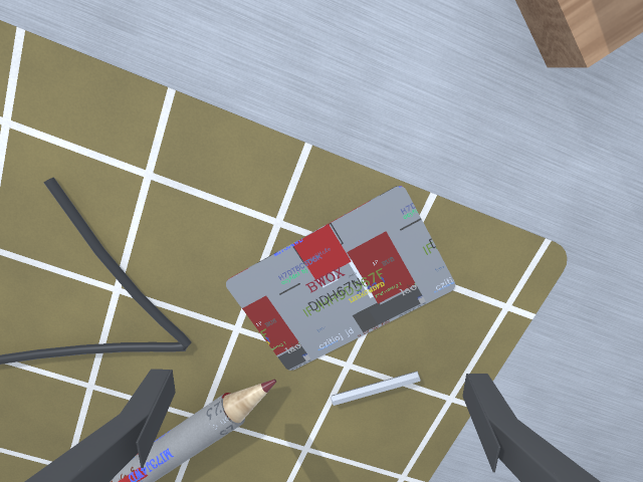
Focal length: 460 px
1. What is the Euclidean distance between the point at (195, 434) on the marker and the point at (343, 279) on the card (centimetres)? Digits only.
9.7
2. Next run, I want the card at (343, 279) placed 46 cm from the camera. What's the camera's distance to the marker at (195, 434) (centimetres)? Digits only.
20.7
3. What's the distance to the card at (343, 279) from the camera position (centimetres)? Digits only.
19.7
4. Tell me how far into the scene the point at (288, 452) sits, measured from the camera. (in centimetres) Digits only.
23.2
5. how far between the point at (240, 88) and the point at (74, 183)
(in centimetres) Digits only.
7.6
